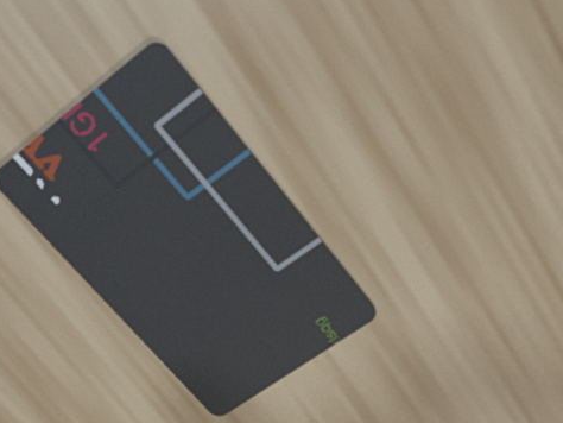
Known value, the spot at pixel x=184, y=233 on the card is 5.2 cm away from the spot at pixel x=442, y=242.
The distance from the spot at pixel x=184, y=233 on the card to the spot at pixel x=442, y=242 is 5.2 cm.
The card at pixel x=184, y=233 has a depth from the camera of 14.7 cm.
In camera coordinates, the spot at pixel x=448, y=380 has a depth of 15.8 cm.
